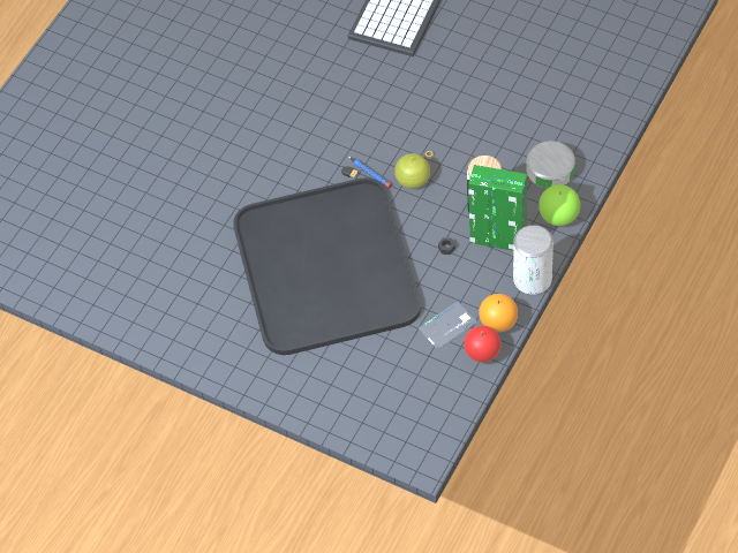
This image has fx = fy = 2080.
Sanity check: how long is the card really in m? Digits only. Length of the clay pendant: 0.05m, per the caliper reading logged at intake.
0.08
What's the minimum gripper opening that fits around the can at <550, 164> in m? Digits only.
0.08
